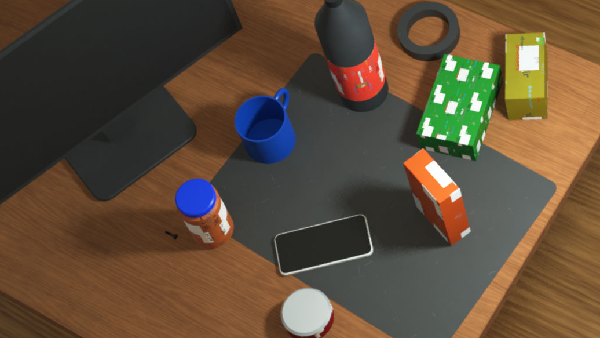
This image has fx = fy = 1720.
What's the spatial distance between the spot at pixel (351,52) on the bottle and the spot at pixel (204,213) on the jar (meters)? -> 0.36m
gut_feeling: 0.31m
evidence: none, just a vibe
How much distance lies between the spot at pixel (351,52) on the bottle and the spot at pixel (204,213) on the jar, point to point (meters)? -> 0.36m
